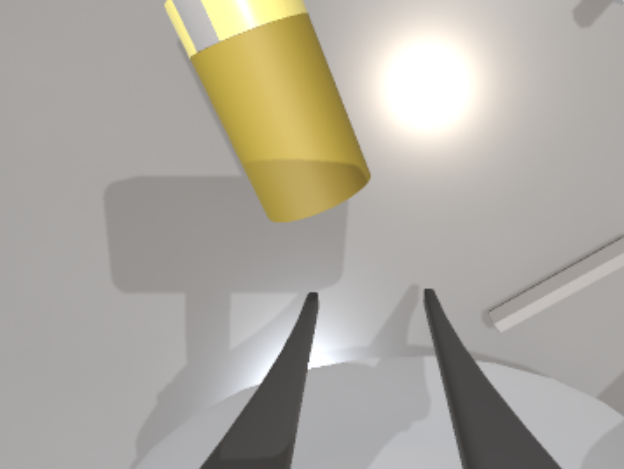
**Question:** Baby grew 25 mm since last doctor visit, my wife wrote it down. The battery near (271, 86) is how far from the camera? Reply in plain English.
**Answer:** The camera is 105 mm from the battery near (271, 86).

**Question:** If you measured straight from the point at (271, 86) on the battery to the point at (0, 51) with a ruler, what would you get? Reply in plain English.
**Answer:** It comes to 93 mm.

